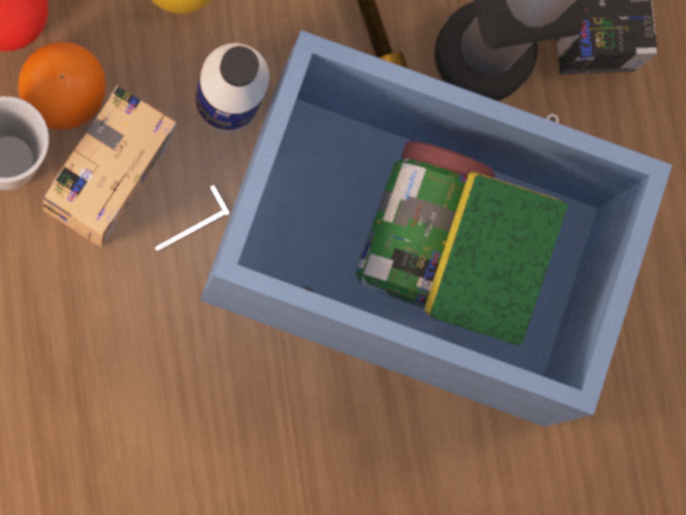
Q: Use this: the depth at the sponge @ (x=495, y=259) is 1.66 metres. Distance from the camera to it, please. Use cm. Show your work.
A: Depth = 166.0 cm (given)
There's nothing to calculate: the depth is 166.0 cm.
